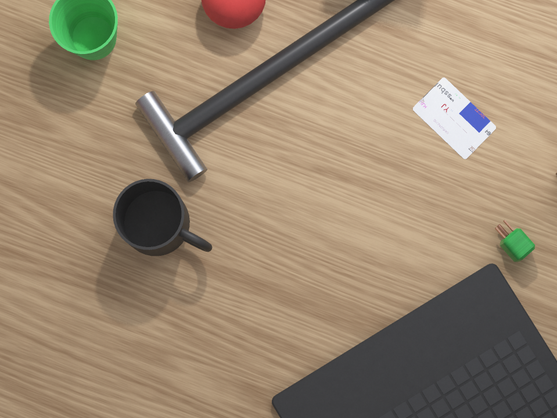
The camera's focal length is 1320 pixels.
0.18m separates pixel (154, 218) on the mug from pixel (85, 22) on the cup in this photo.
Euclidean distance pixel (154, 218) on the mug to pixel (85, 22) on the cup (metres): 0.18
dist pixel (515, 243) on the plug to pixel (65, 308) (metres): 0.38
